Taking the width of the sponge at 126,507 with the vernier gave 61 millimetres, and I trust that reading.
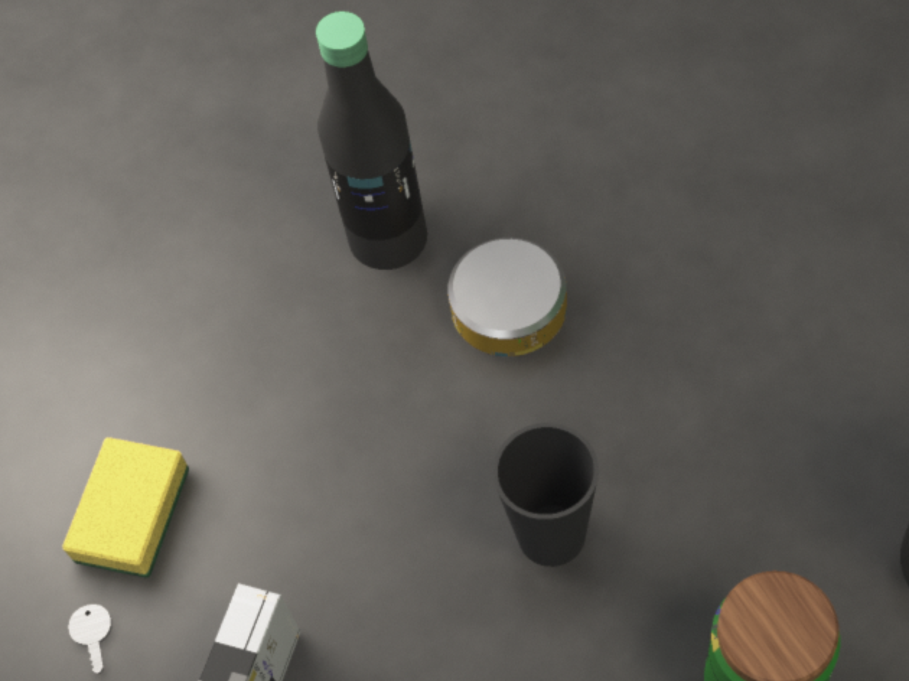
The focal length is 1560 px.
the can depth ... 1108 millimetres
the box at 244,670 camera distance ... 948 millimetres
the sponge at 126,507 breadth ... 61 millimetres
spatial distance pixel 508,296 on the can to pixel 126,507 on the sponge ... 300 millimetres
